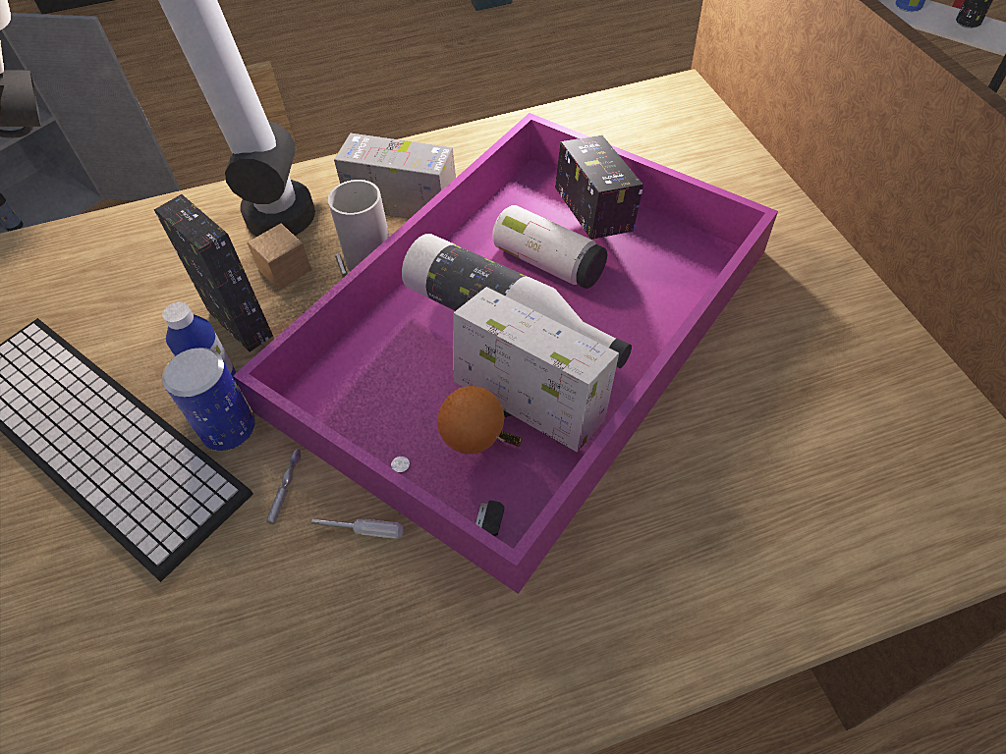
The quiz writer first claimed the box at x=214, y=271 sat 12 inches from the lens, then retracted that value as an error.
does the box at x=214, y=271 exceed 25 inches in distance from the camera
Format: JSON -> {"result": true}
